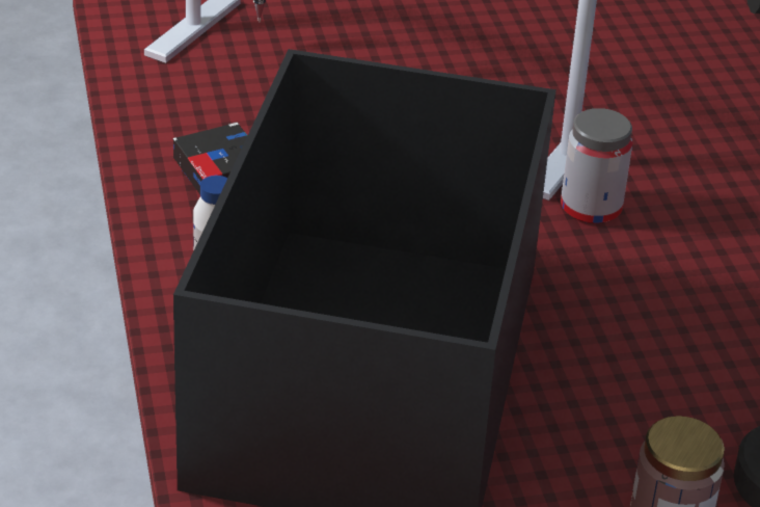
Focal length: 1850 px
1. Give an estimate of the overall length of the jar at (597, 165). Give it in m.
0.12 metres.
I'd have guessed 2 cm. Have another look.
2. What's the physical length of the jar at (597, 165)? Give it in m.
0.12 metres.
